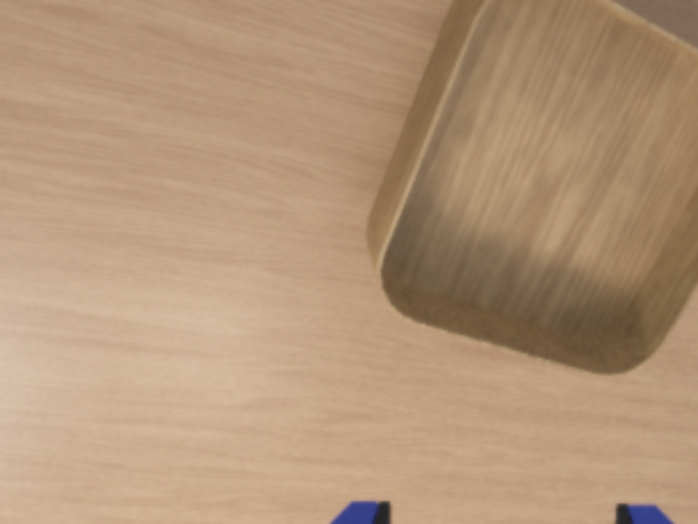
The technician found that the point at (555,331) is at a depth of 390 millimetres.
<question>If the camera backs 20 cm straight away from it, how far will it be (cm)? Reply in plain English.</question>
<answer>That comes to 59 cm.</answer>
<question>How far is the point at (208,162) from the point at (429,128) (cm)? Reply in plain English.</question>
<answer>I get 10.3 cm.</answer>
